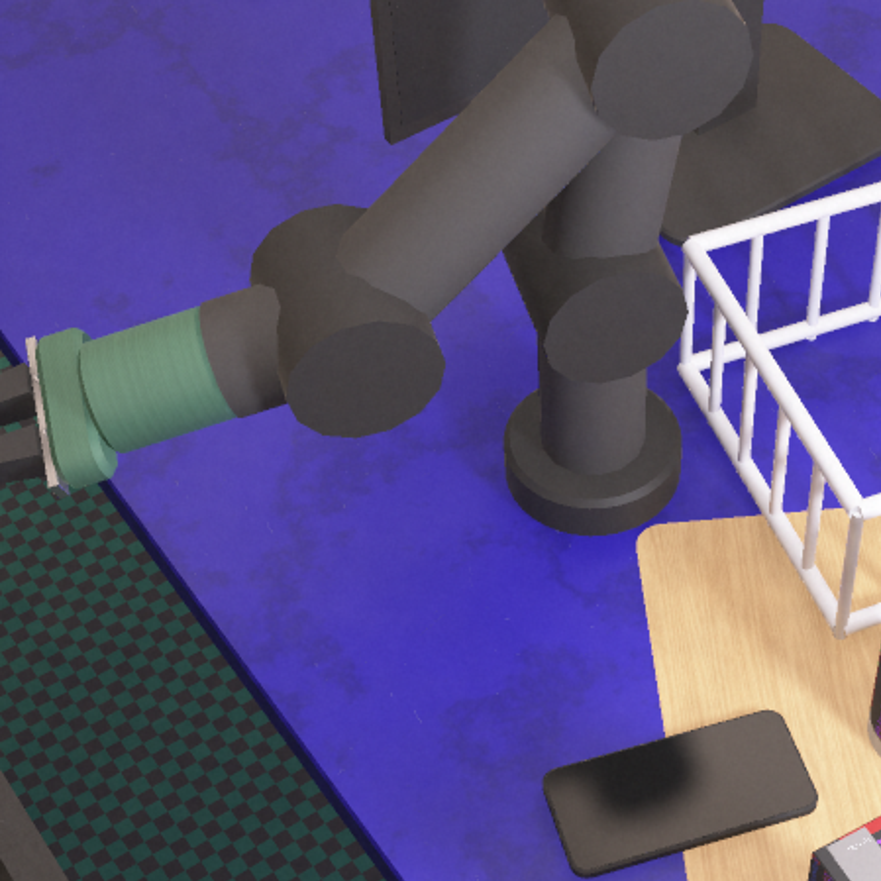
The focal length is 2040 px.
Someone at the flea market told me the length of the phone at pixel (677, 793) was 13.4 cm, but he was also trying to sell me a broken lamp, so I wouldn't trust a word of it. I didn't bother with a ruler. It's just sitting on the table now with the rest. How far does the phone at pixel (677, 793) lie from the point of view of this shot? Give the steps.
Real span ≈ 14.4 cm
Edge pixels: (556, 828), (799, 757)
Span in the image = √((799 - 556)² + (828 - 757)²) = 253 px
Distance = focal length · real span / span in the image = 2040 · 14.4 / 253 = 116.1 cm
